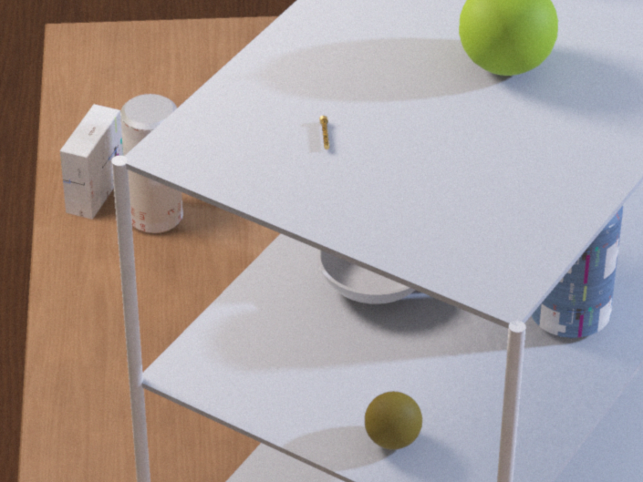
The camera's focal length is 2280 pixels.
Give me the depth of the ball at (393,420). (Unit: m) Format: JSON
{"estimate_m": 1.65}
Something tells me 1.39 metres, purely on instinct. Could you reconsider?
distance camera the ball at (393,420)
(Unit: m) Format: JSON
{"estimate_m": 1.65}
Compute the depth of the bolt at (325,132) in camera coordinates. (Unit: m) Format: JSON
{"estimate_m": 1.61}
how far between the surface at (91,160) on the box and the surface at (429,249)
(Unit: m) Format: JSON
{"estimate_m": 0.72}
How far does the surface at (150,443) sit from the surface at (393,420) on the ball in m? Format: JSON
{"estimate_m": 0.39}
